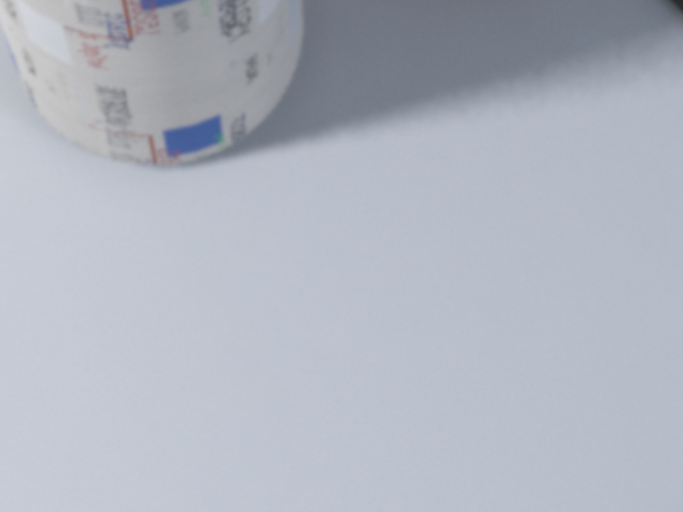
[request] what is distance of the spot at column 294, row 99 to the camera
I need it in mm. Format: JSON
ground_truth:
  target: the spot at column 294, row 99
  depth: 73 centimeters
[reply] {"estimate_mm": 730}
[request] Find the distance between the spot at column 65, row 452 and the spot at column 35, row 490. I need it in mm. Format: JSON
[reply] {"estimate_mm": 14}
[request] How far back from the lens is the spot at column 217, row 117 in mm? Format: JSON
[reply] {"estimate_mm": 692}
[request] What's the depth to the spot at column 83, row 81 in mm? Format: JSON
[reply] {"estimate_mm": 659}
